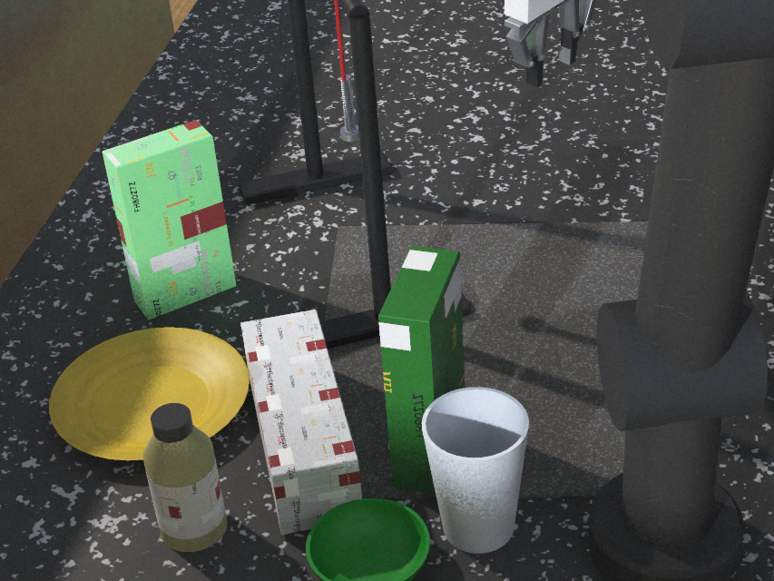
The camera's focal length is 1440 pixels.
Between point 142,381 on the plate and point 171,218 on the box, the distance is 15.2 cm.
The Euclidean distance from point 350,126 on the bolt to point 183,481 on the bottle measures 37.6 cm.
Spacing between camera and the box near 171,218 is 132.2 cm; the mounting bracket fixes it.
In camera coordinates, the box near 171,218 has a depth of 132.2 cm.
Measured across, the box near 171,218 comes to 9.8 cm.
